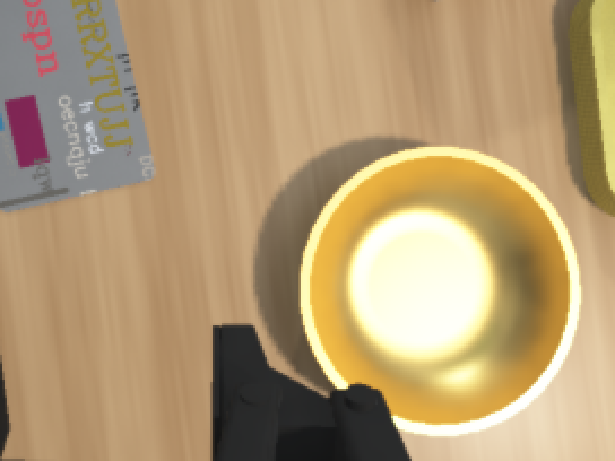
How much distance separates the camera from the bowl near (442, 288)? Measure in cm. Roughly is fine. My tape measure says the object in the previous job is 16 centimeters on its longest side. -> 30
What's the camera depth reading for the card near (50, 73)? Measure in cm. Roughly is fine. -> 28
